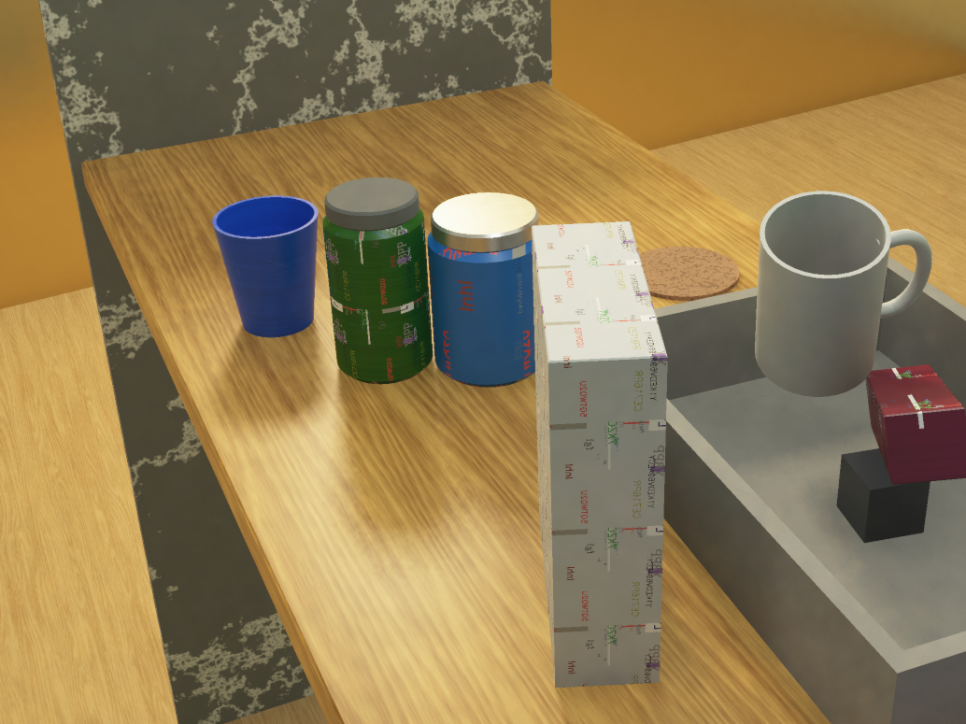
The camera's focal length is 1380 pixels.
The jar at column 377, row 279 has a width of 0.073 m.
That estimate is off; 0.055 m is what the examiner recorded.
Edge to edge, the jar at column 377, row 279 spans 0.055 m.
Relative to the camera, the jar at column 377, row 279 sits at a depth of 0.761 m.
